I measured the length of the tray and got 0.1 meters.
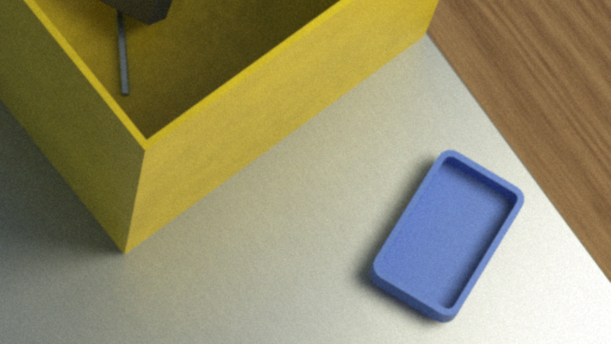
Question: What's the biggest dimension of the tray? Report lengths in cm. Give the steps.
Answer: Physical span ≈ 10.0 cm (as stated)
Answer: 10.0 cm
